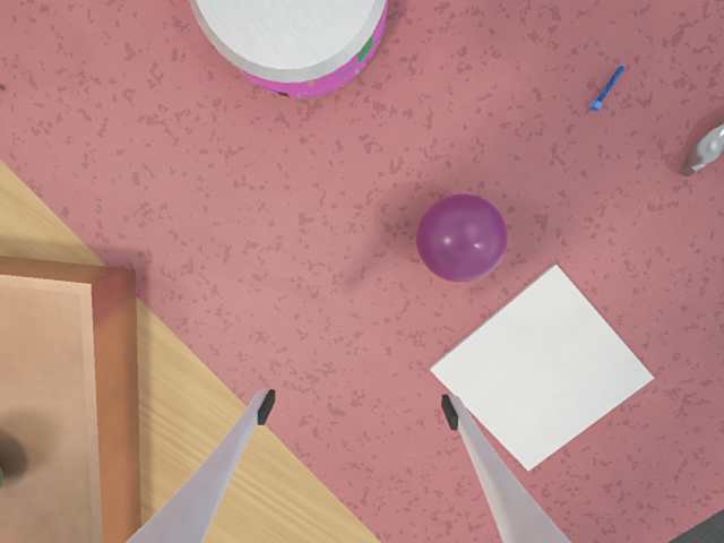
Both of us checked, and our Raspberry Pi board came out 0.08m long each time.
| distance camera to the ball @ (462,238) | 0.16m |
